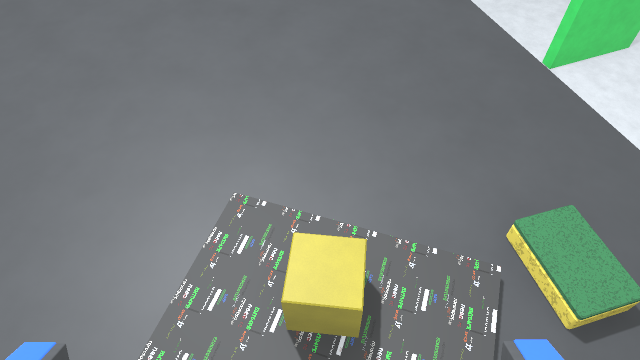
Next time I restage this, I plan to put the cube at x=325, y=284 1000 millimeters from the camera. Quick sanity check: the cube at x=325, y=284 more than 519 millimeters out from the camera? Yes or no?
no
